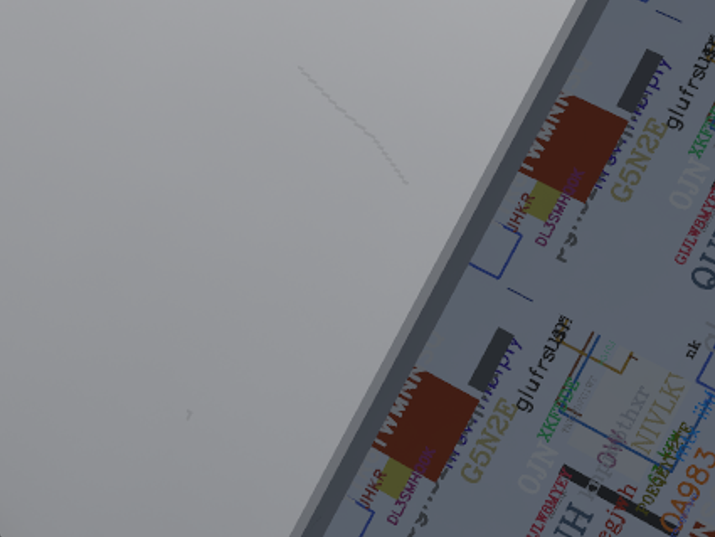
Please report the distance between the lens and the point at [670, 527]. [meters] around 0.948 metres
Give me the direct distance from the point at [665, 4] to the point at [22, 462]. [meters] around 0.789 metres
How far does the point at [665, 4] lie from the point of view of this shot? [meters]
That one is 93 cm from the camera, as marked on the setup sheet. 0.93 metres
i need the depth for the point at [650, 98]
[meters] around 0.924 metres
